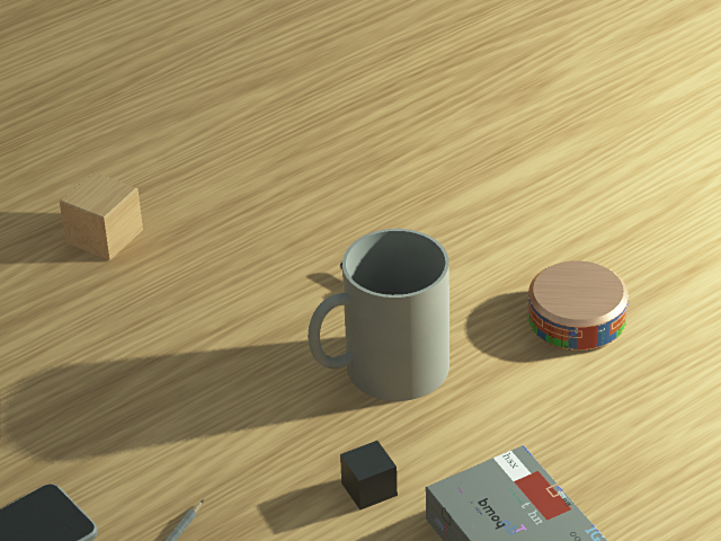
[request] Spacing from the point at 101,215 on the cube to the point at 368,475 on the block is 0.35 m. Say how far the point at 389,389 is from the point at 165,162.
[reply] ~0.35 m
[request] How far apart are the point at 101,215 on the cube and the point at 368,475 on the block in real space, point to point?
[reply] 0.35 m
